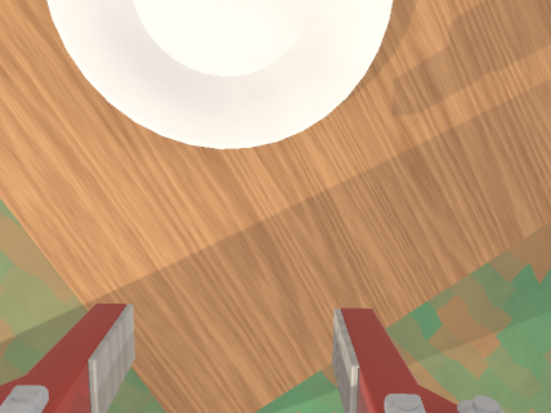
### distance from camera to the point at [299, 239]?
Around 286 mm

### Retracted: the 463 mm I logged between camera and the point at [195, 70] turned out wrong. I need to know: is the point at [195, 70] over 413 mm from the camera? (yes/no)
No

